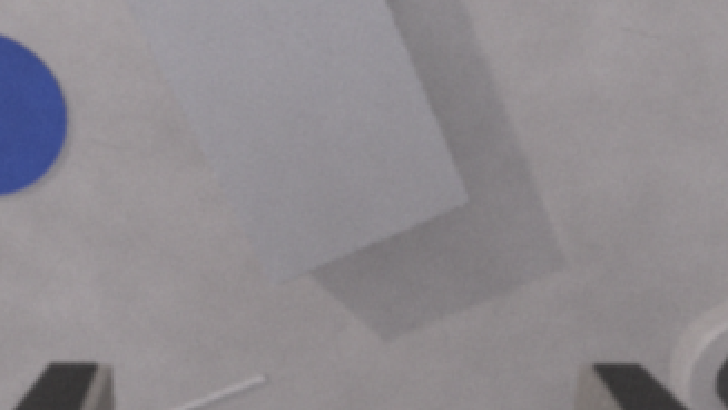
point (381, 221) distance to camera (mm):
436
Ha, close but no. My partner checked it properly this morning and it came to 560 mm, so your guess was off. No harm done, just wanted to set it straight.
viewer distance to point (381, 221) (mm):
560
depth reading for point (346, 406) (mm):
700
